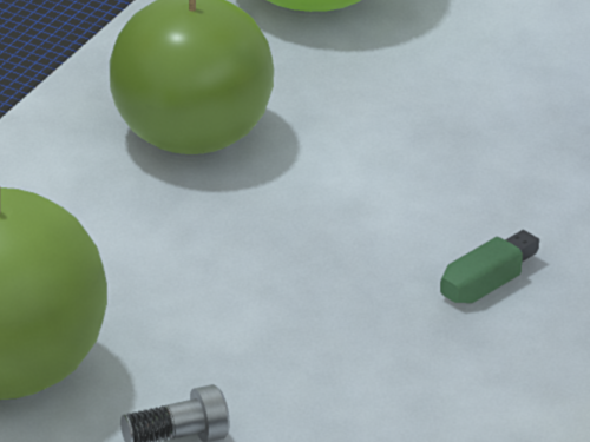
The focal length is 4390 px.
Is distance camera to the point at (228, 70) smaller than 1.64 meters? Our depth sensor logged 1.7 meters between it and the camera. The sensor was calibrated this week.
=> nope
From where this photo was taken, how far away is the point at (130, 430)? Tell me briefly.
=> 1.57 meters from the camera.
